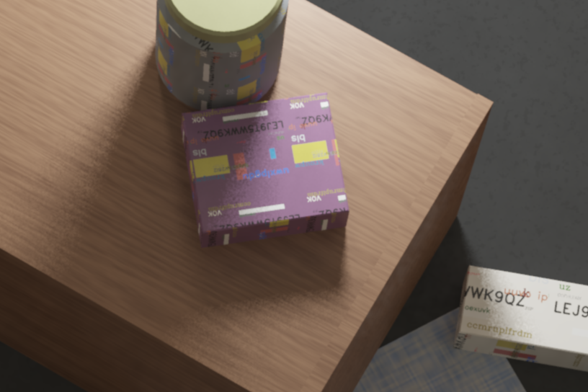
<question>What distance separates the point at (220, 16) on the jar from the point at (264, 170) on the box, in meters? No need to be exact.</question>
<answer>0.1 m.</answer>
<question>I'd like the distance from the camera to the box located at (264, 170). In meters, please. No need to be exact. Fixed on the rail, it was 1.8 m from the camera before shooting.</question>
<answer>1.8 m.</answer>
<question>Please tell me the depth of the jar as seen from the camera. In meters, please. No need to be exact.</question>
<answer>1.7 m.</answer>
